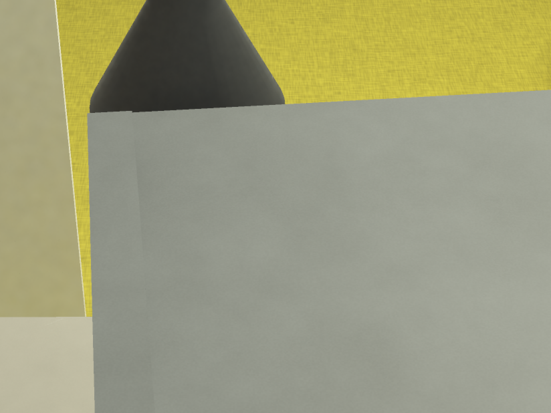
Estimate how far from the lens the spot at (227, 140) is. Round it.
It's about 19in away.

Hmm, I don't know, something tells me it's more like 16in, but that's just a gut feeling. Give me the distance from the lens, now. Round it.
Maybe 19in.

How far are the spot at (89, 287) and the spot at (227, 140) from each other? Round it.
~65in

